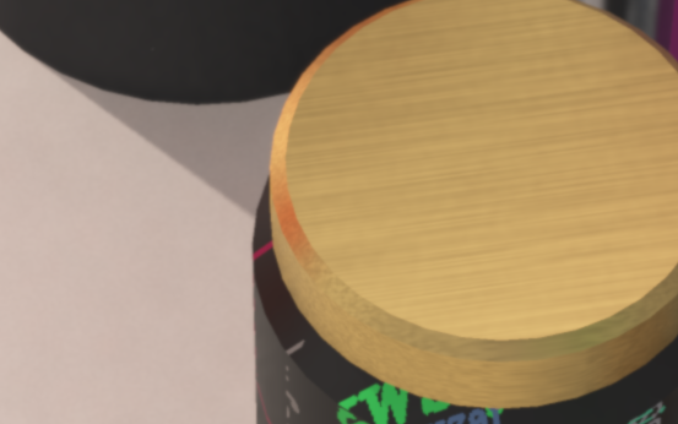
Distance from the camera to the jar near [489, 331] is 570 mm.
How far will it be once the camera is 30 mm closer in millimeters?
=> 540 mm
